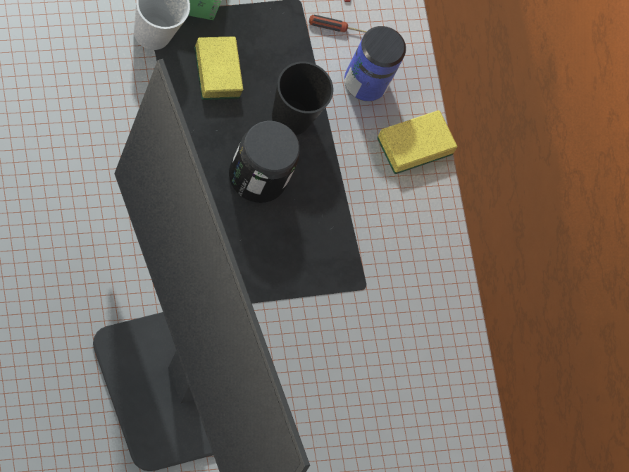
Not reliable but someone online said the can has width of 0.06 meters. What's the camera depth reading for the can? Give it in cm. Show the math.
Real size ~ 6.5 cm
Edges: (355, 53), (395, 73)
Apparent size = sqrt((395 - 355)**2 + (73 - 53)**2) = 45 px
Focal length ~ 3440 px
Distance = focal length * real size / apparent size = 3440 * 6.5 / 45 = 496.9 cm
